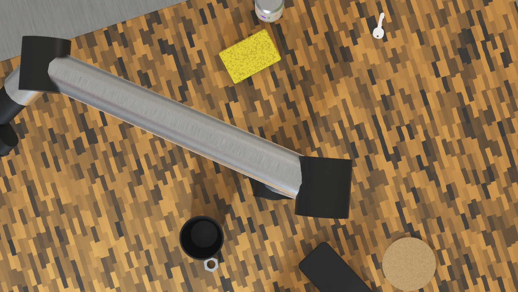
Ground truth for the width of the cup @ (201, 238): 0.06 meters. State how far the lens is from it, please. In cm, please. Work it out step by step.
True size = 6.0 cm (your figure)
Edges: (179, 238), (223, 238)
Size in the image = 223 - 179 = 44 px
Focal length ≈ 990 px
Depth = focal length · true size / size in the image = 990 · 6.0 / 44 = 135.0 cm
